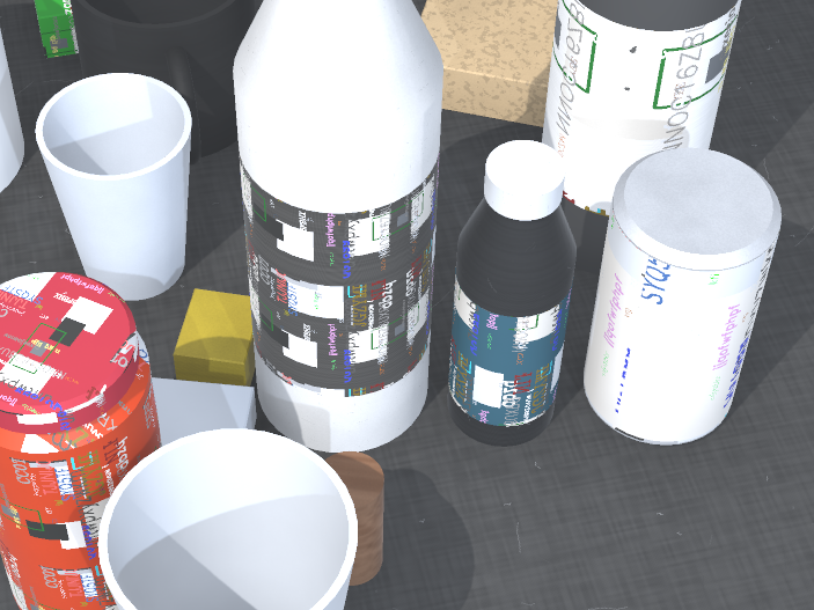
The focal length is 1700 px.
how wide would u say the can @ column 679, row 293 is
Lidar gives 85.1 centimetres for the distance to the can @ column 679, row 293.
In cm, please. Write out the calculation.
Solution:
Distance = 85.1 cm (from the question)
Edge pixels: (600, 274), (754, 317)
Span in the image = sqrt((754 - 600)^2 + (317 - 274)^2) = 160 px
Physical span = distance * span in the image / focal length = 85.1 * 160 / 1700 = 8.0 cm
